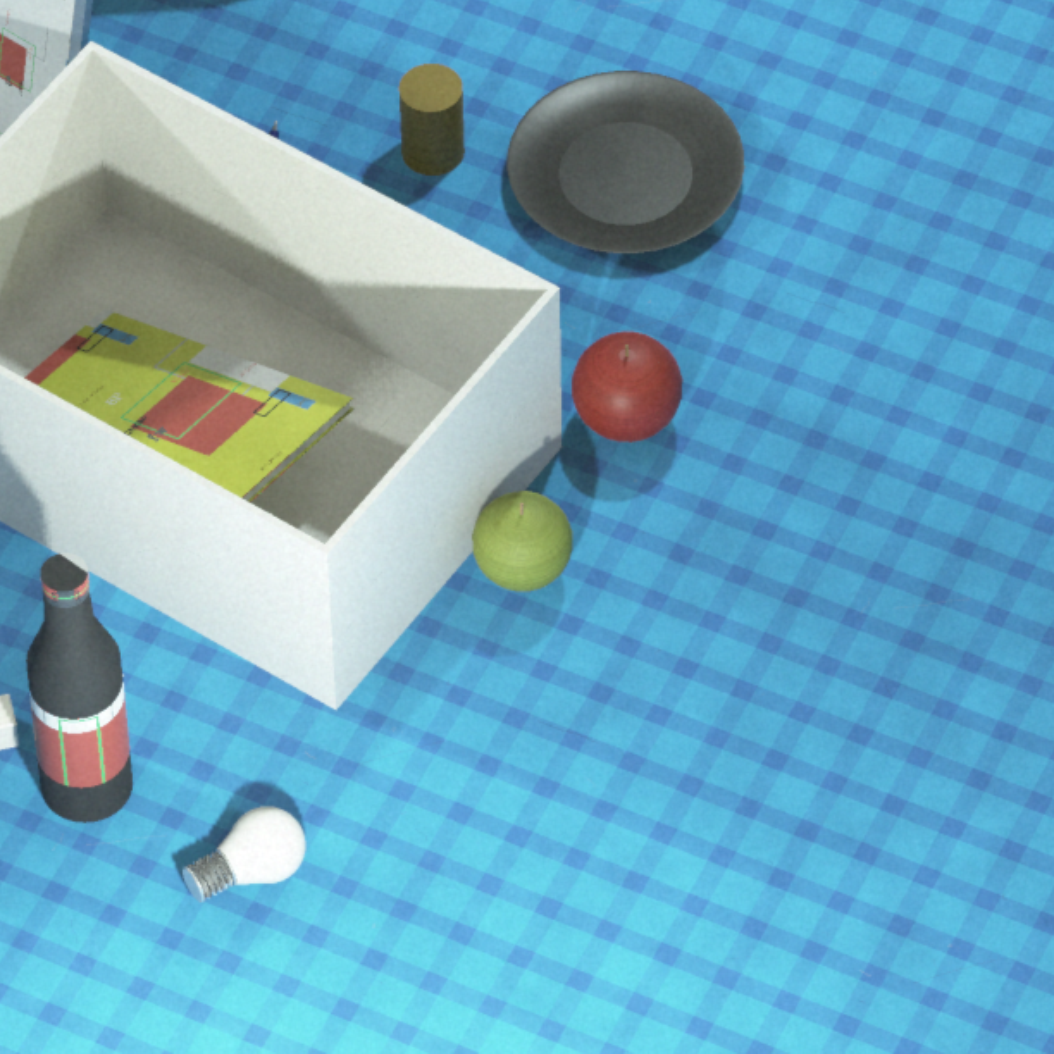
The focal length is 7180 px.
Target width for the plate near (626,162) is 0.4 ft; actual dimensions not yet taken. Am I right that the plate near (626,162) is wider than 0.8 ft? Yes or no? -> no
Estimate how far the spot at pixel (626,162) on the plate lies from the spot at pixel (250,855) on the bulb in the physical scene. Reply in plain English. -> 2.1 ft or so.
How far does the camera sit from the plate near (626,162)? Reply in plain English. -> 16.2 ft from the camera.
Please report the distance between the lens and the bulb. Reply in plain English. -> The bulb sits about 14.9 ft away.
